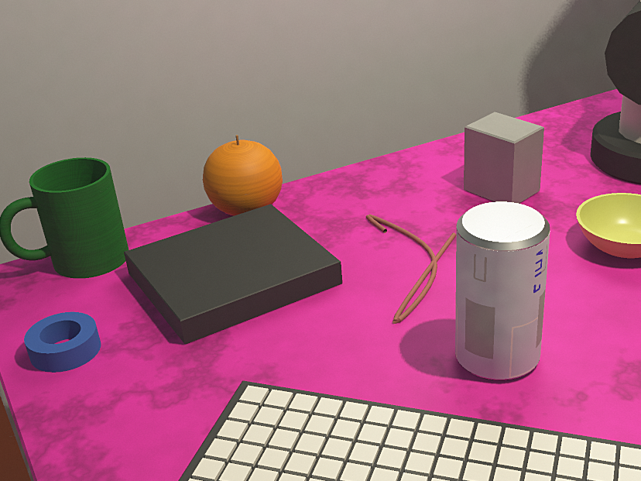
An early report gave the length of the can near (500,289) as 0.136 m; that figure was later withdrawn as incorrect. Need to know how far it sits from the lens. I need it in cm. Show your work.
Actual size ≈ 13.3 cm
Edge pixels: (491, 380), (505, 202)
Apparent size = sqrt((505 - 491)^2 + (380 - 202)^2) = 179 px
Focal length ≈ 880 px
Distance from the camera = focal length * actual size / apparent size = 880 * 13.3 / 179 = 65.4 cm
